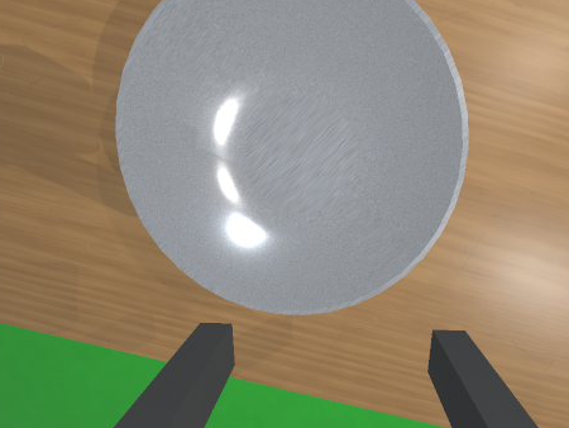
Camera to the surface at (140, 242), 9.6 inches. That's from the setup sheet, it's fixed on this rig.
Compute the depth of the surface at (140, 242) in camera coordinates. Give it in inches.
9.6
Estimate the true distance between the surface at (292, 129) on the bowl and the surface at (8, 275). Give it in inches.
9.8
